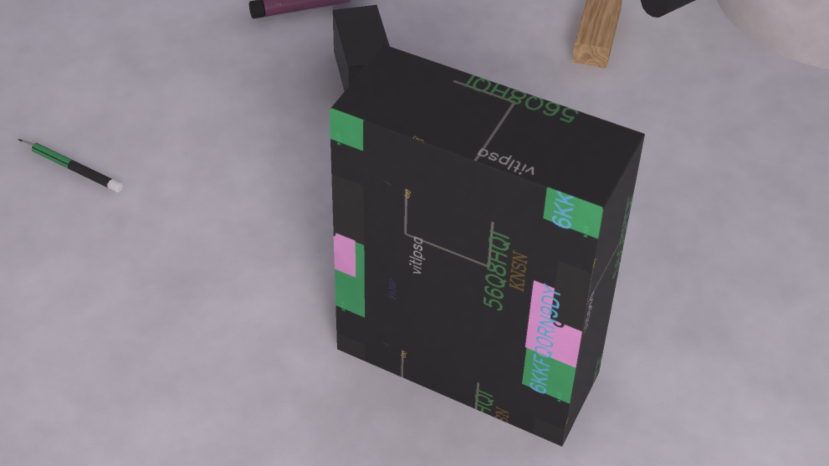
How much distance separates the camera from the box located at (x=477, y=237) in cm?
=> Seen from the camera, the box located at (x=477, y=237) lies at a depth of 69.9 centimeters.
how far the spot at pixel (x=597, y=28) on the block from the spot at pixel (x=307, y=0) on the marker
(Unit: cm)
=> From the spot at pixel (x=597, y=28) on the block to the spot at pixel (x=307, y=0) on the marker it is 23.1 centimeters.
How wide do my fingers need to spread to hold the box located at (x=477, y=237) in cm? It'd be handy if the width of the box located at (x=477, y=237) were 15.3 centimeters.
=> The width across the box located at (x=477, y=237) works out to 16.5 centimeters.
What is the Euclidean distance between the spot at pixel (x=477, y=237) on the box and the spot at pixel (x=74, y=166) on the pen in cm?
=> Taking depth into account, the spot at pixel (x=477, y=237) on the box and the spot at pixel (x=74, y=166) on the pen are 36 centimeters apart.
